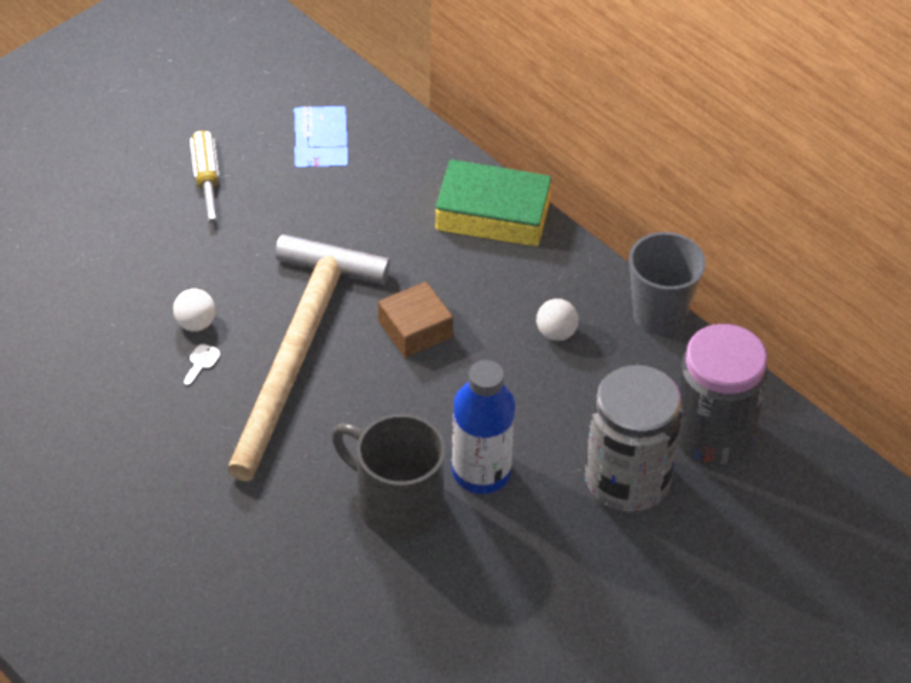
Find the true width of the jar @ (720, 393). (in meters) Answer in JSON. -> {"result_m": 0.08}
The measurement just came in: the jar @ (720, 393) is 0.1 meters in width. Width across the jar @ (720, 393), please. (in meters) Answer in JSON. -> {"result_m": 0.1}
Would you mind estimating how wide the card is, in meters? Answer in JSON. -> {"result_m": 0.07}
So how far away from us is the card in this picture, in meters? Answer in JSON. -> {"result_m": 3.02}
